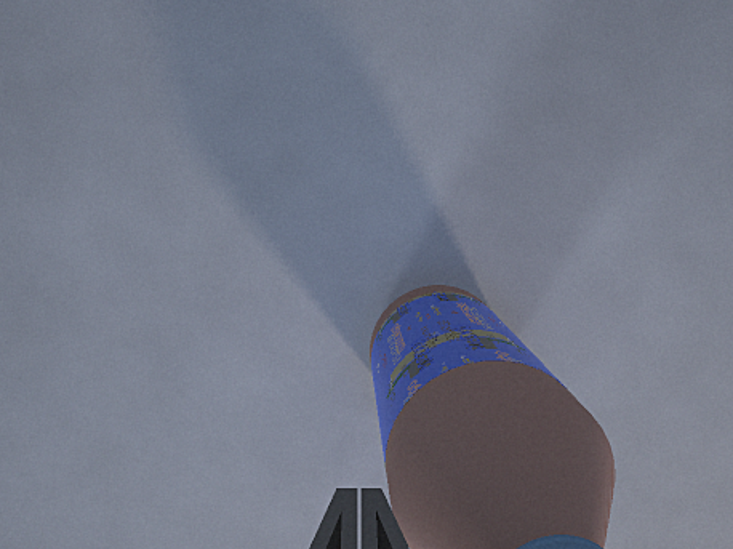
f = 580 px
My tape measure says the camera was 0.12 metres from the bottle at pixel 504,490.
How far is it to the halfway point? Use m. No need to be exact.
0.06 metres

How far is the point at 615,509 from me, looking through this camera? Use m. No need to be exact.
Roughly 0.28 metres

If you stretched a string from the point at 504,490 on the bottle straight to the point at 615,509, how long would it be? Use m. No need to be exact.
Roughly 0.19 metres

